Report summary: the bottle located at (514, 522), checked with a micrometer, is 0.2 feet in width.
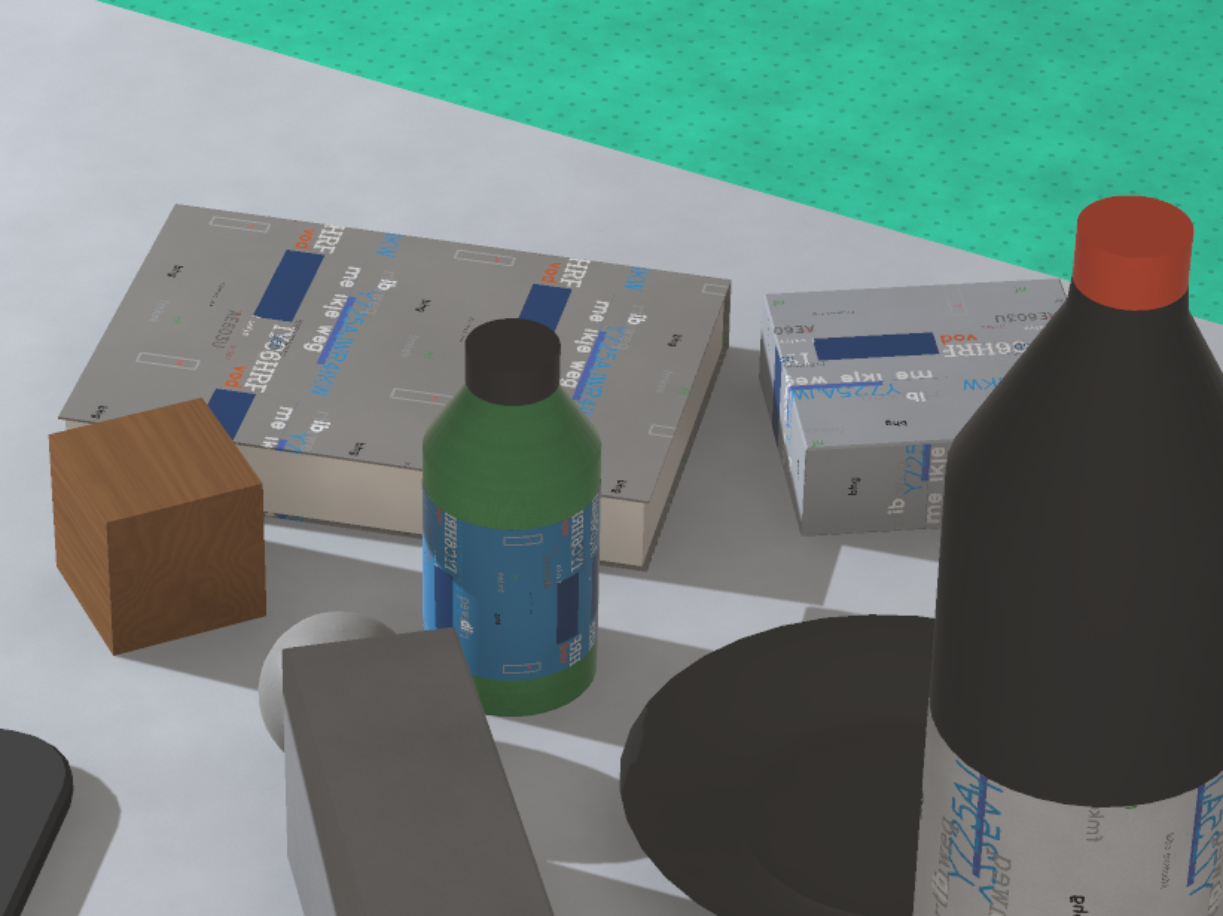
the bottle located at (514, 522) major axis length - 0.5 feet.
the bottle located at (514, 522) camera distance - 5.5 feet.
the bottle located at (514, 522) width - 0.2 feet.
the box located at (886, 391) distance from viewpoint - 6 feet.
